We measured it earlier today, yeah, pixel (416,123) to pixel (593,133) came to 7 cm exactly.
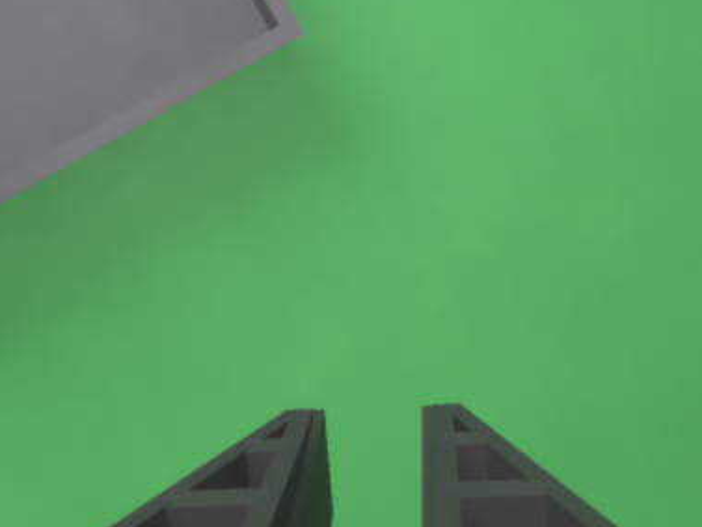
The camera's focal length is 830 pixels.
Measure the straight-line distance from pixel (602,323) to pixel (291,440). 26 cm.
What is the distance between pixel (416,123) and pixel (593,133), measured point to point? 7 cm.
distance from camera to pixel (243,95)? 28.3 cm.
